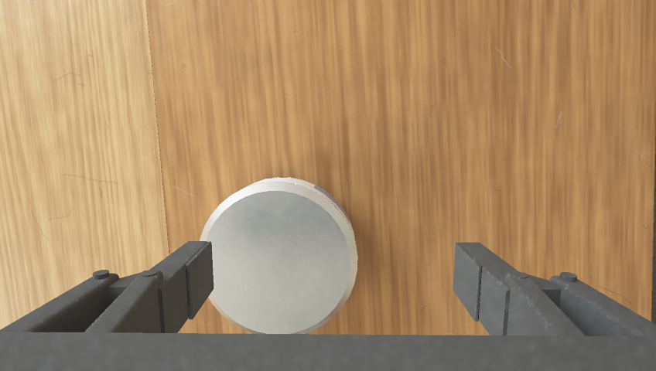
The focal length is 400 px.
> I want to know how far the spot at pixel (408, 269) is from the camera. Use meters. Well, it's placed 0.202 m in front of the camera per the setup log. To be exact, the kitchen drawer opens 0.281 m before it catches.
0.202 m
